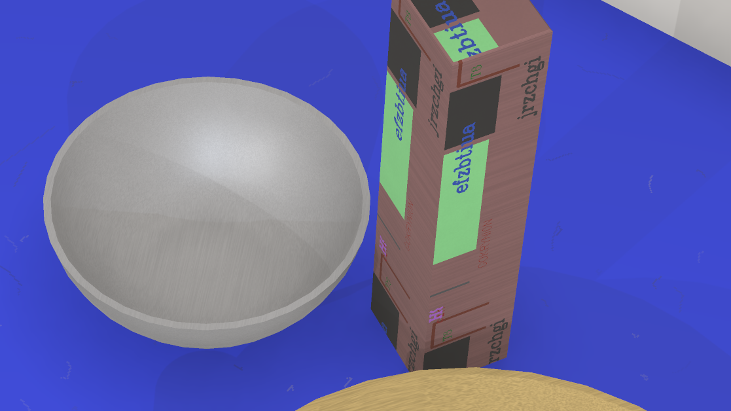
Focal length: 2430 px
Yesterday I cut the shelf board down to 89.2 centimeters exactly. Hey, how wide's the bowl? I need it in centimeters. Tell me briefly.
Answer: roughly 12.9 centimeters
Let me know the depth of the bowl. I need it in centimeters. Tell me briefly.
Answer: About 101.2 centimeters from the camera.
